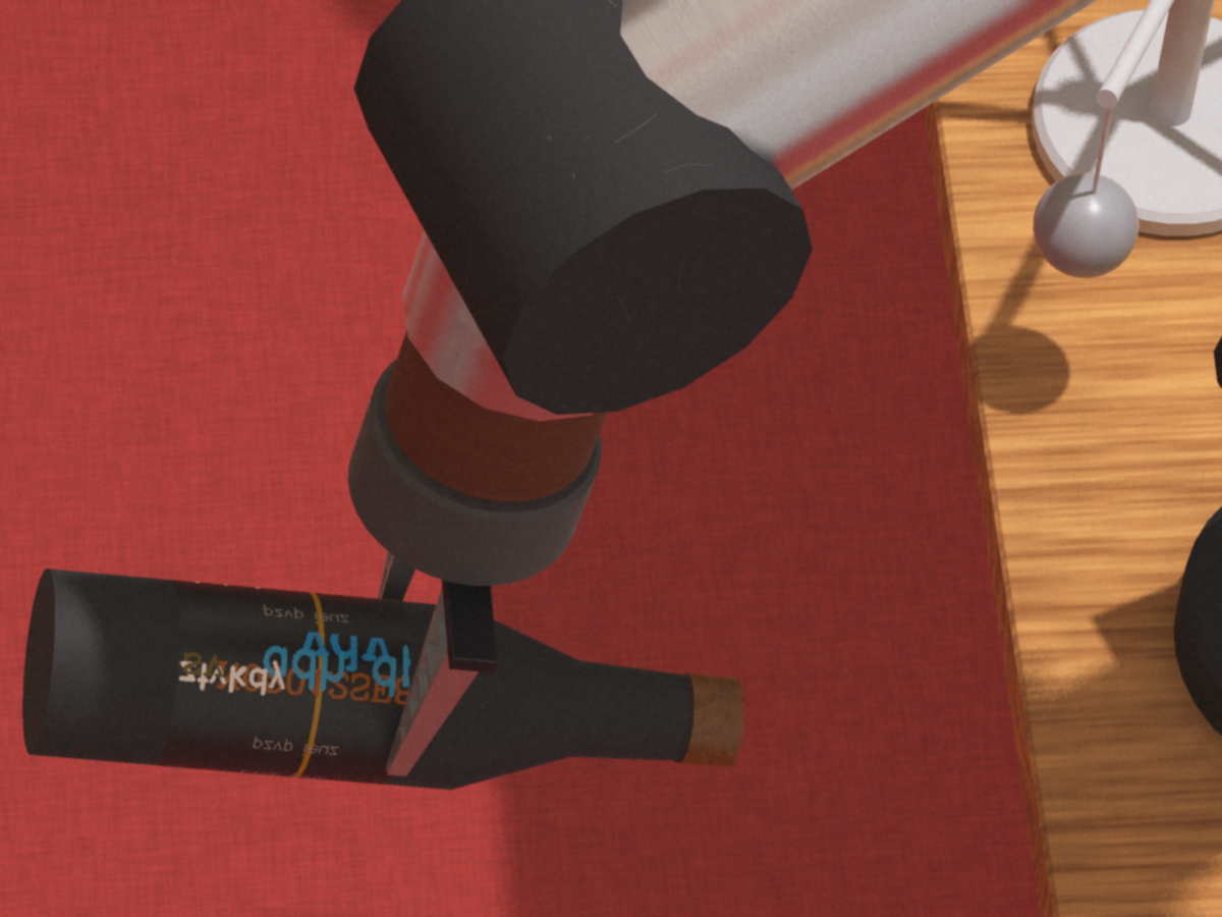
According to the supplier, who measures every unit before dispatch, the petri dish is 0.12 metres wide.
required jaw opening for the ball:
0.04 metres
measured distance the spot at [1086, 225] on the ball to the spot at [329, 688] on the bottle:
0.43 metres
